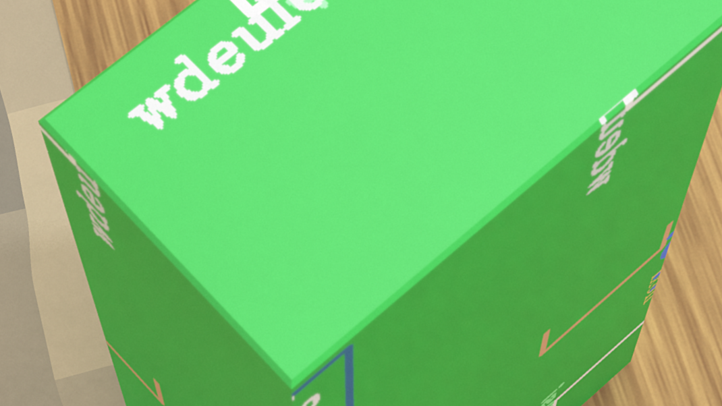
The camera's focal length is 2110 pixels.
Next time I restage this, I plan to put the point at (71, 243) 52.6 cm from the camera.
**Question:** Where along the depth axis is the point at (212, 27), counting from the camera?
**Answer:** 31.7 cm

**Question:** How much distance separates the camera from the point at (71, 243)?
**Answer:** 47.7 cm

